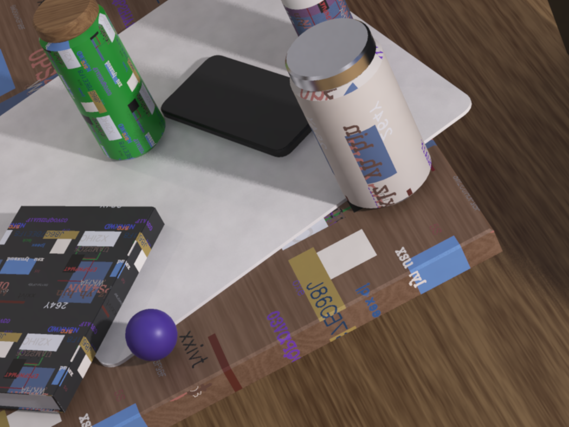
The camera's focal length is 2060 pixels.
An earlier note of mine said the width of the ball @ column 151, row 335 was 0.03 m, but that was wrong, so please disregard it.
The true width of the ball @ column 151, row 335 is 0.04 m.
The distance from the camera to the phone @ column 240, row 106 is 1.75 m.
